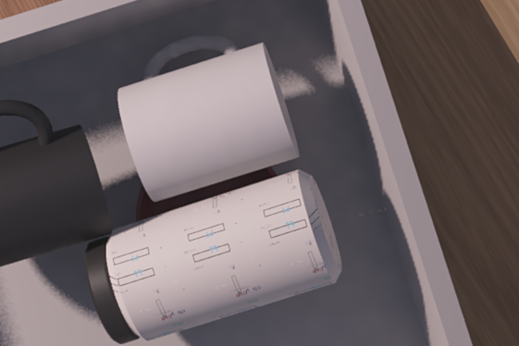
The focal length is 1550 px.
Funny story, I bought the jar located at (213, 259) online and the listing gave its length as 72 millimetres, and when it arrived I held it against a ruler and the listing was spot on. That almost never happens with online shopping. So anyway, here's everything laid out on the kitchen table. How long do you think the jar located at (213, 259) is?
72 millimetres.
